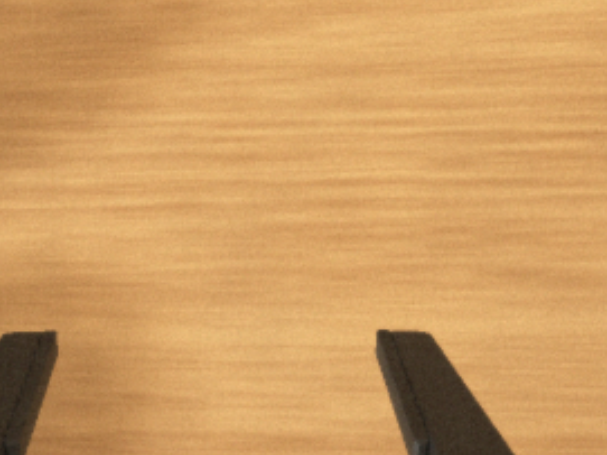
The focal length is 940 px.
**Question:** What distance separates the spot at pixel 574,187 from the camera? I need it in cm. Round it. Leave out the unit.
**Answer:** 18

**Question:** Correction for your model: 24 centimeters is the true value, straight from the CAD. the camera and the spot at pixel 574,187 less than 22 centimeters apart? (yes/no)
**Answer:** No.

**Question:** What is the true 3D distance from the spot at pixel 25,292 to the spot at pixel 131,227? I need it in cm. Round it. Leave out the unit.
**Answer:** 3

